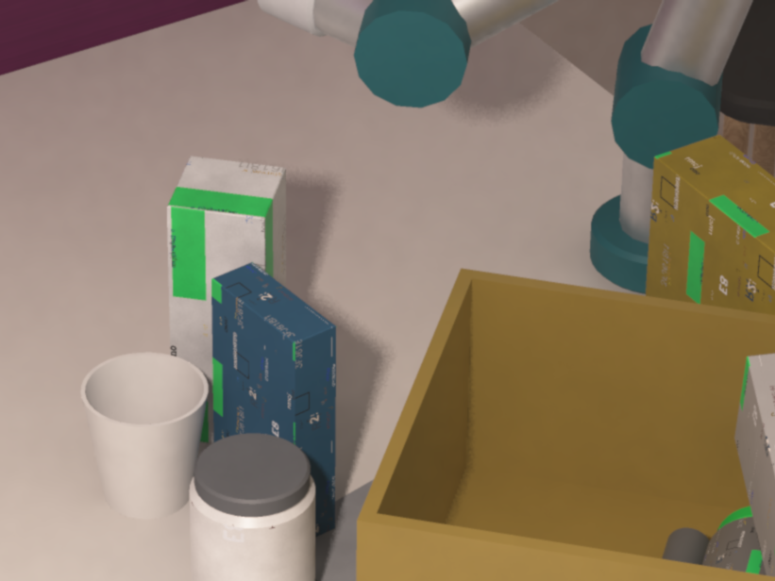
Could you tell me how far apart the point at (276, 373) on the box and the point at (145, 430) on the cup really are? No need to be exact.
About 0.1 meters
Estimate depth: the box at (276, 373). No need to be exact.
About 2.7 meters
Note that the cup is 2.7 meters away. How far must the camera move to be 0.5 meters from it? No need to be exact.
2.2 meters
